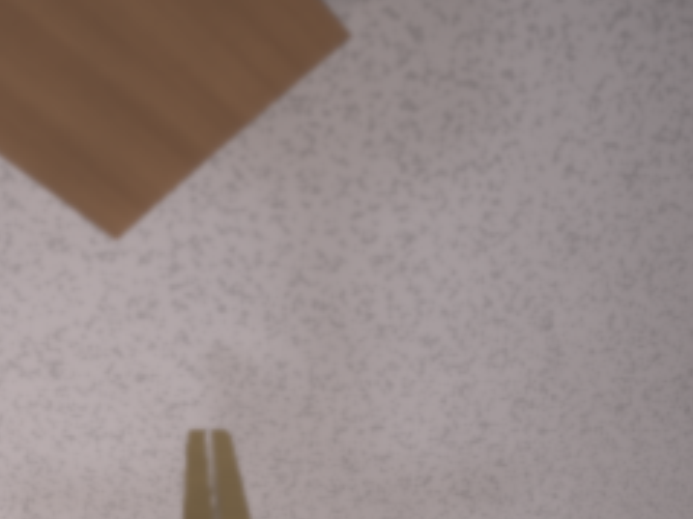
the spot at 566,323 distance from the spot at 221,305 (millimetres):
83
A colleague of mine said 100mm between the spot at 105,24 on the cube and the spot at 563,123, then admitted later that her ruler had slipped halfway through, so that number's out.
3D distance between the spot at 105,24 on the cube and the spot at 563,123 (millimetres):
94
